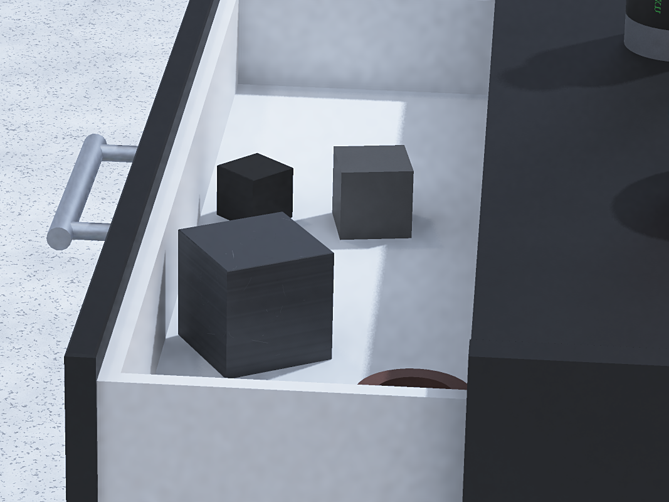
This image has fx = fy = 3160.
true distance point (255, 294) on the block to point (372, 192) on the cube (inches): 6.2
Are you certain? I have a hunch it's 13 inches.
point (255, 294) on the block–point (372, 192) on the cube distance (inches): 6.2
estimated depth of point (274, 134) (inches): 61.9
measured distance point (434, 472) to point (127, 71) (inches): 59.6
